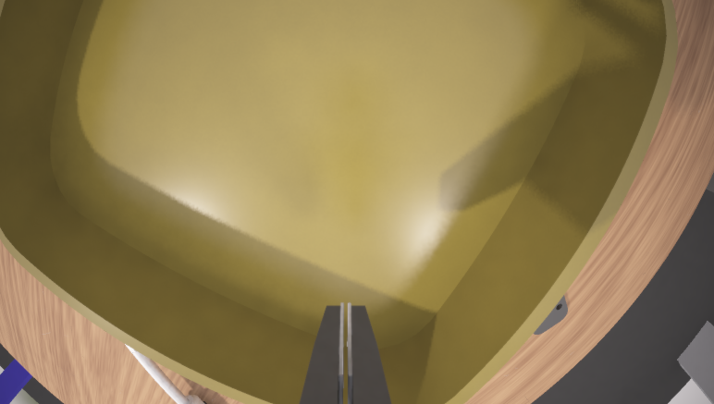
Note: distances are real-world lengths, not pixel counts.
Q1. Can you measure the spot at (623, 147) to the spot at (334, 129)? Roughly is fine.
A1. 10 cm

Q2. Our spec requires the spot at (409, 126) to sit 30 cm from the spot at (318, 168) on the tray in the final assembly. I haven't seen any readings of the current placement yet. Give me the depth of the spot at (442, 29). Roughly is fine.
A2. 10 cm

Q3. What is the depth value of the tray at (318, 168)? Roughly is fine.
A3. 11 cm

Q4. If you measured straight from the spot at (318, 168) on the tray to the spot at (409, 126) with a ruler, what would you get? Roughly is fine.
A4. 4 cm

